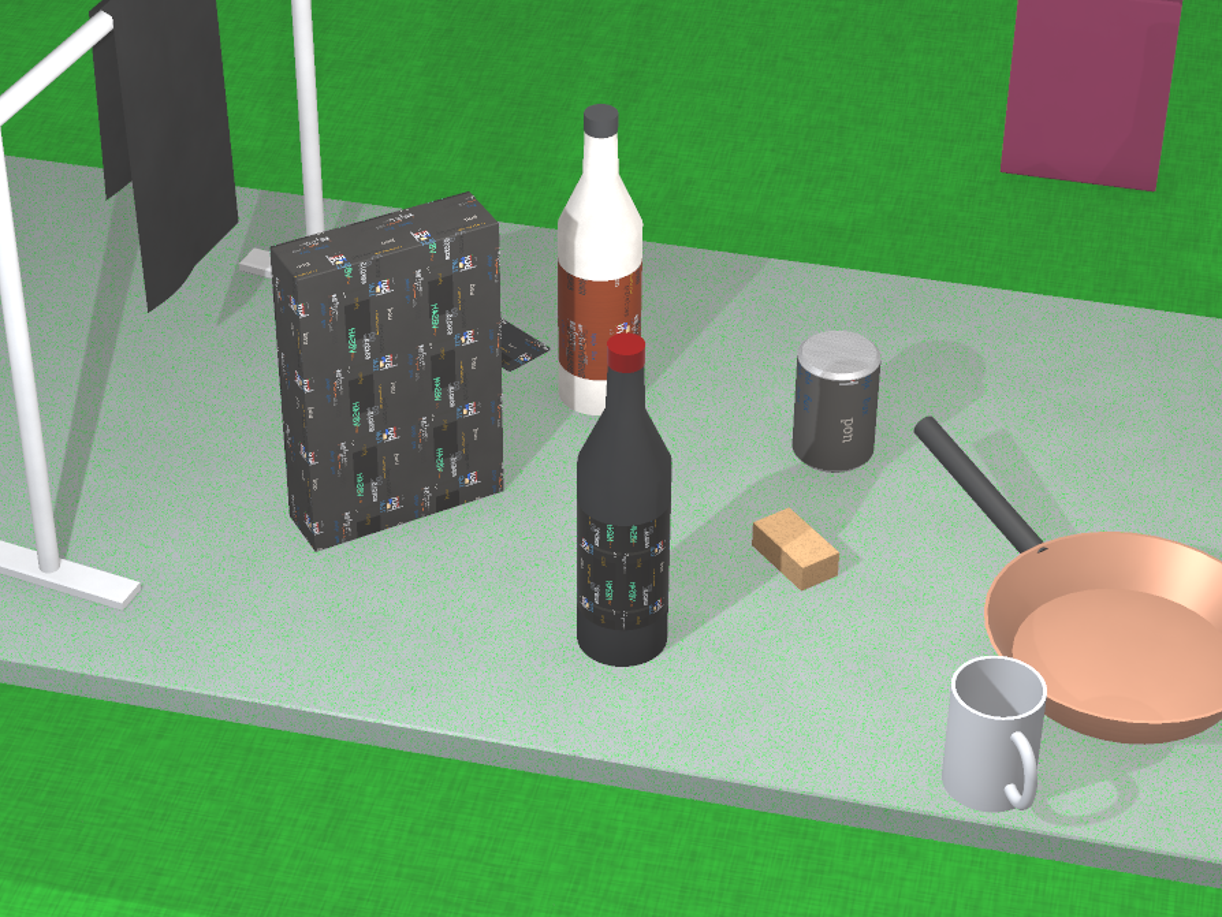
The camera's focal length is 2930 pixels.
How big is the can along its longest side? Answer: ~0.13 m
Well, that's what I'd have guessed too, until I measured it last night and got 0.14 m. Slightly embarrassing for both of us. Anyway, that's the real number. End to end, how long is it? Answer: 0.14 m
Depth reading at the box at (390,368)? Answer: ~2.74 m
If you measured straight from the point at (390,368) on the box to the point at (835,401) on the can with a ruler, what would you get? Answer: ~0.45 m
